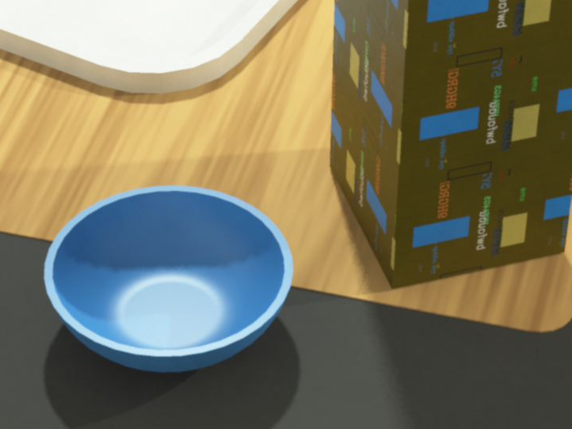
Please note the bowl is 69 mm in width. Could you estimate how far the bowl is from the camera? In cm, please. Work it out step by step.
Physical size = 6.9 cm (from the question)
Endpoints: (44, 278), (291, 278)
Apparent size = 291 − 44 = 247 px
Focal length ≈ 2200 px
Distance = focal length × physical size ÷ apparent size = 2200 × 6.9 ÷ 247 = 61.5 cm
